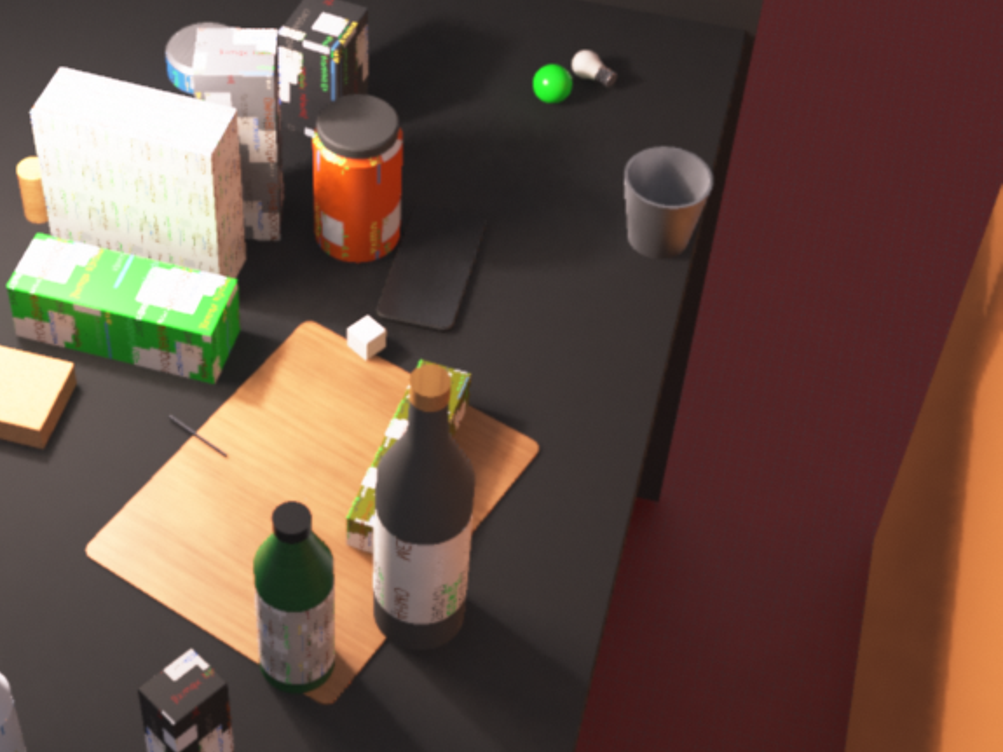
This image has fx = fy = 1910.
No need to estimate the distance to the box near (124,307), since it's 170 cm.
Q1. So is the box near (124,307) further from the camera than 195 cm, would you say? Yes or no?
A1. no

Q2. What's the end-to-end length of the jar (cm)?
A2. 16

